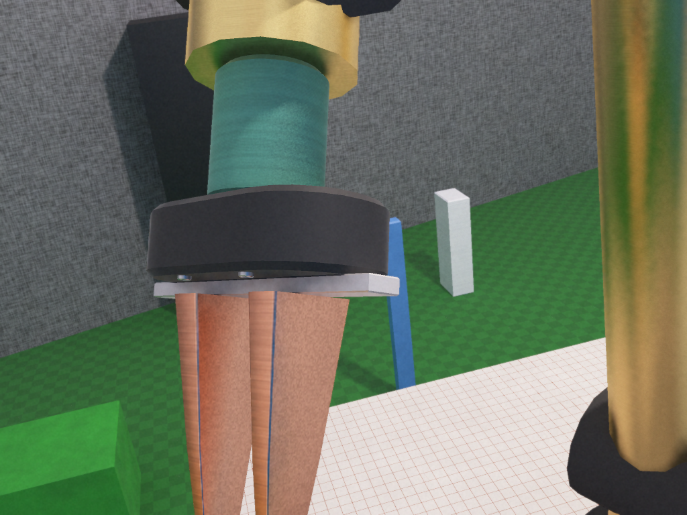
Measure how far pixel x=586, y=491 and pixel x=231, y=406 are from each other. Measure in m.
0.328 metres
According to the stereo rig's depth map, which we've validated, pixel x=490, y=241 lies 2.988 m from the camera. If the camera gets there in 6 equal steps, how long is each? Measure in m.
0.498 metres
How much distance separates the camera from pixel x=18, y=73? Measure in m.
2.281 metres
